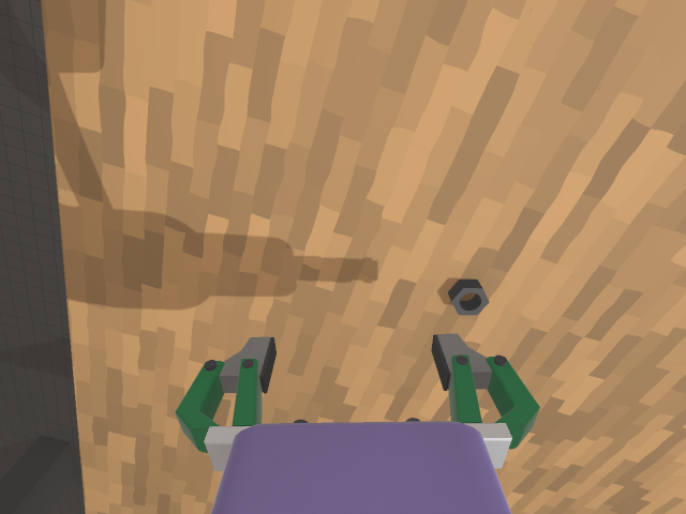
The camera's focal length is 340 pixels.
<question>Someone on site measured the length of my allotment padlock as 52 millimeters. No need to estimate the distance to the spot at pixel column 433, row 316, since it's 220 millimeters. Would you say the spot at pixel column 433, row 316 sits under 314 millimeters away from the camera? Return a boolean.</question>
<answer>true</answer>
